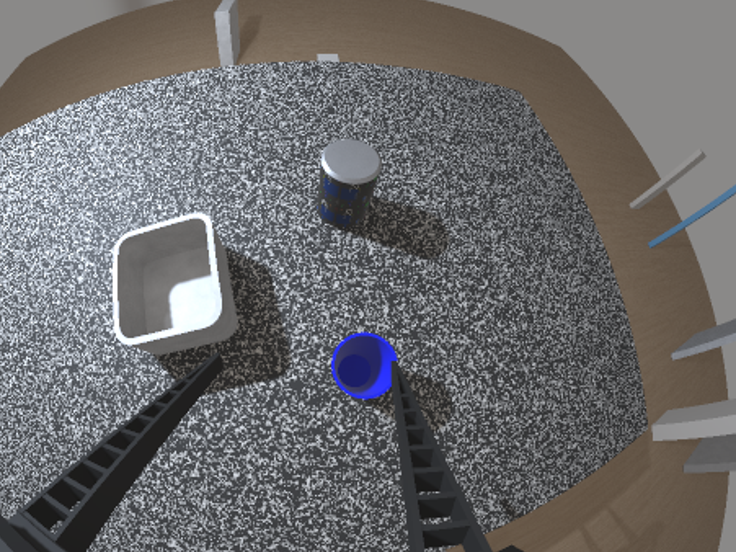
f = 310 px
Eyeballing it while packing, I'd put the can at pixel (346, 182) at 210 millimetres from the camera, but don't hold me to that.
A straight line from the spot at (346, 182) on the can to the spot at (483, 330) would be 278 millimetres long.
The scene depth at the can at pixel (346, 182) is 339 millimetres.
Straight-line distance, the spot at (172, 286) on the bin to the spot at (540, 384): 552 millimetres.
